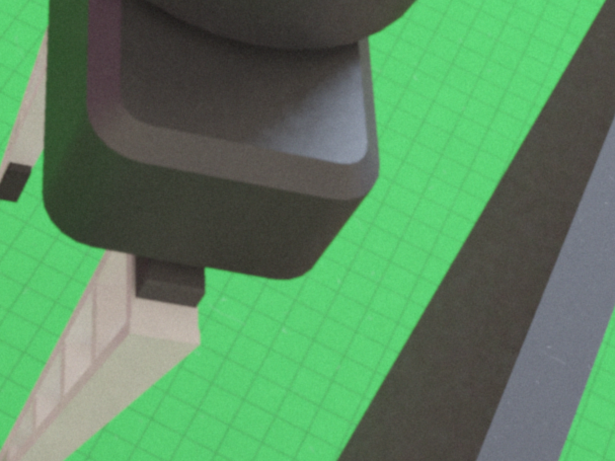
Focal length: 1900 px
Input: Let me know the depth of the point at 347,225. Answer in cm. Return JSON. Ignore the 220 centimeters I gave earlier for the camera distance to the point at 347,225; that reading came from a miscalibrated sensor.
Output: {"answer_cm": 162.4}
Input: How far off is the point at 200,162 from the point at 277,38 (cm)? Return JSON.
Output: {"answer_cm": 2.5}
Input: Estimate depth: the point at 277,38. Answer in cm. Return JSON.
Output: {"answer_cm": 30.3}
